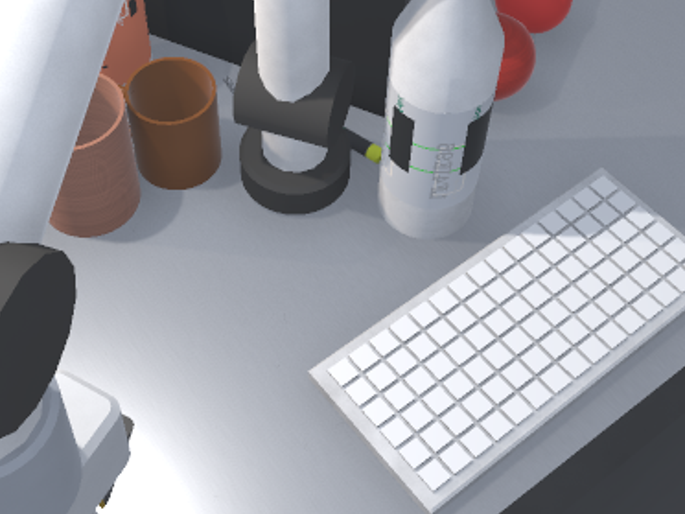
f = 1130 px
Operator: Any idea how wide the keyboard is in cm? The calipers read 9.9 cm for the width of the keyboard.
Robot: 9.9
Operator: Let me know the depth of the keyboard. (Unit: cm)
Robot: 61.1
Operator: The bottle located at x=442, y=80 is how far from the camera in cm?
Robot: 56.1
